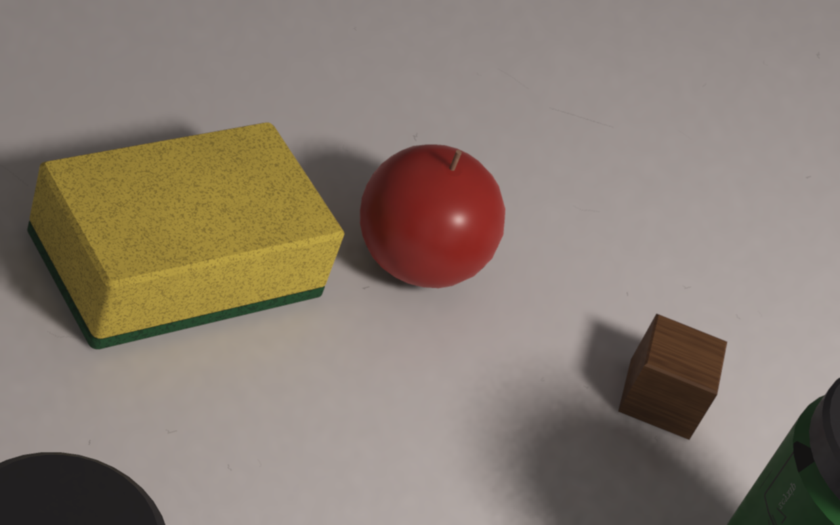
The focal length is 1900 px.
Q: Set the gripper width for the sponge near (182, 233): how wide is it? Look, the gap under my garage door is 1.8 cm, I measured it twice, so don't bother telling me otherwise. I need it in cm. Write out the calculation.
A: Distance ≈ 80.1 cm
Edge pixels: (164, 140), (207, 323)
Size in the image = sqrt((207 - 164)^2 + (323 - 140)^2) = 188 px
Physical size = distance * size in the image / focal length = 80.1 * 188 / 1900 = 7.9 cm
